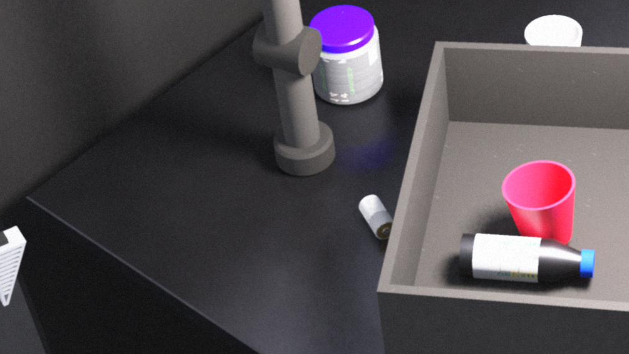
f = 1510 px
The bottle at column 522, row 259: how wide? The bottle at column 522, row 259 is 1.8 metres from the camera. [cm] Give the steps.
Distance from the camera = 180.0 cm (given)
Edge pixels: (525, 281), (528, 237)
Size in the image = √((528 - 525)² + (281 - 237)²) = 44 px
Real size = distance from the camera × size in the image / focal length = 180.0 × 44 / 1510 = 5.2 cm
